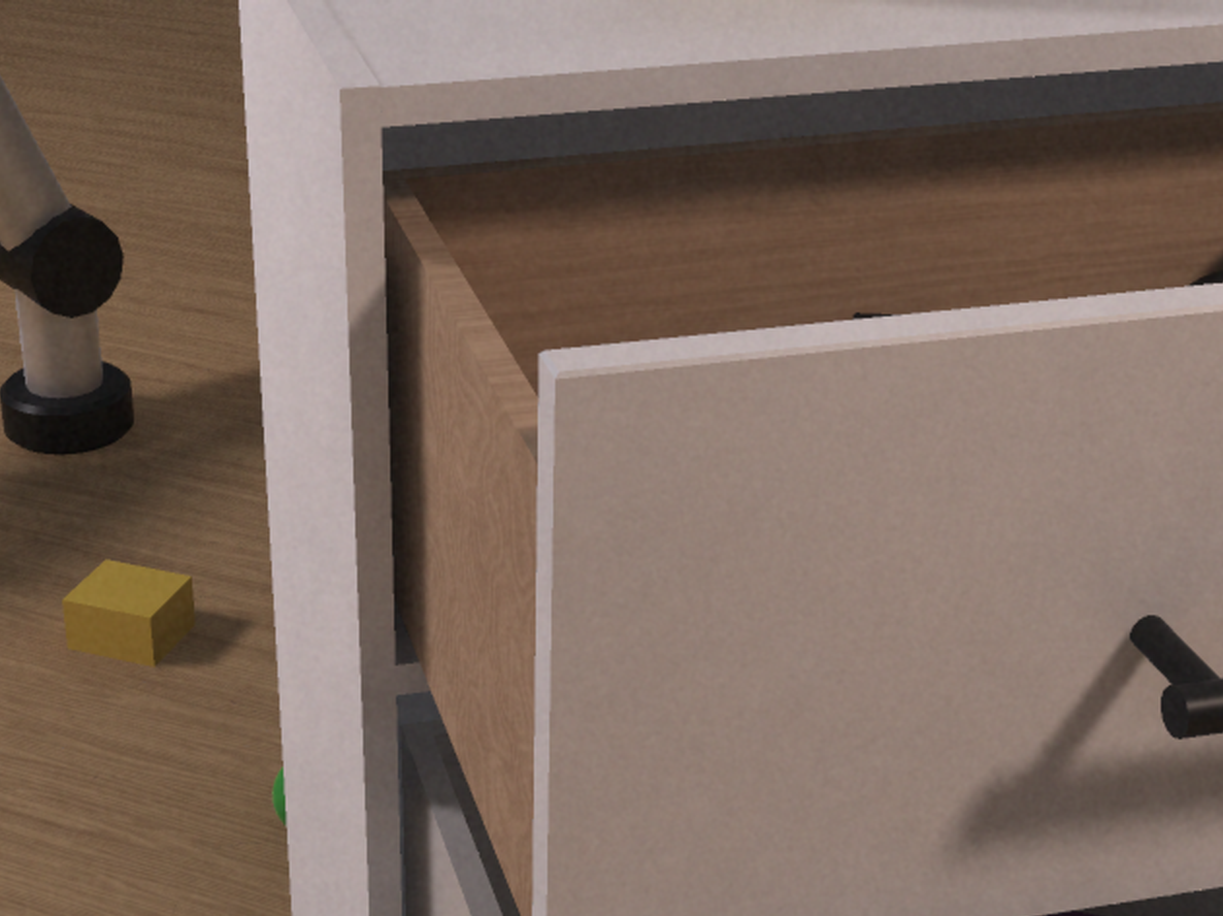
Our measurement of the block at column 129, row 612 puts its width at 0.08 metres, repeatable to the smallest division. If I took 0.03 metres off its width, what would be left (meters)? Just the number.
0.05
